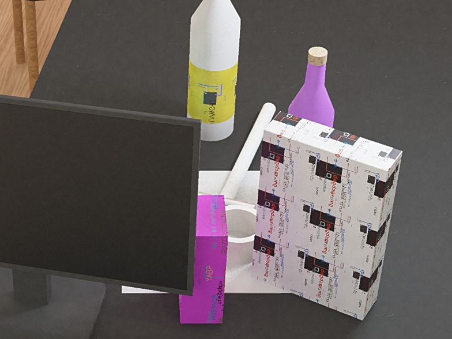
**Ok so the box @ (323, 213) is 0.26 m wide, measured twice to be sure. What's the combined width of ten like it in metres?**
That comes to 2.6 m.

